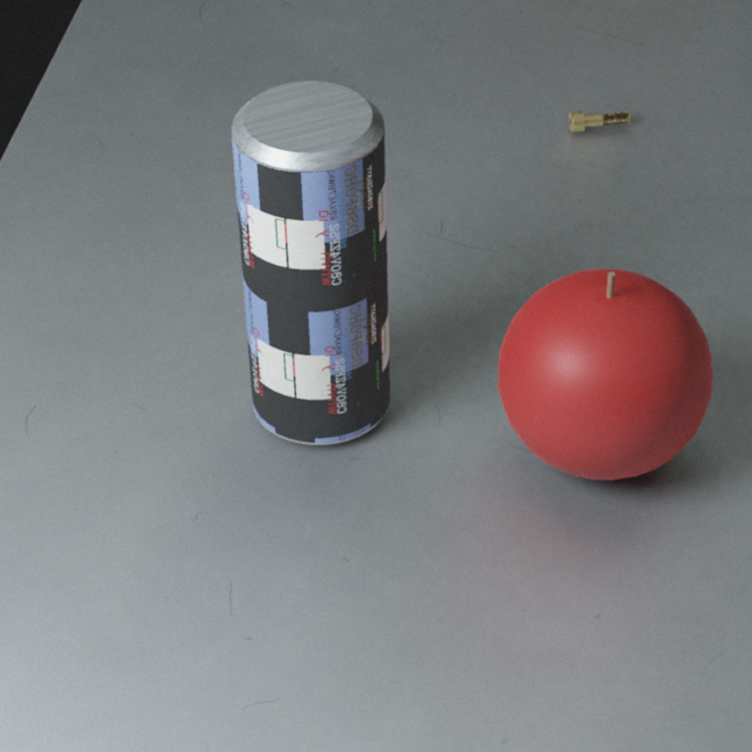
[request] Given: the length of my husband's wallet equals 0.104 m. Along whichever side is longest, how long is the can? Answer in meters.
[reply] 0.139 m, roughly.
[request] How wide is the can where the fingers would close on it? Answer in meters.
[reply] That'd be about 0.052 m.
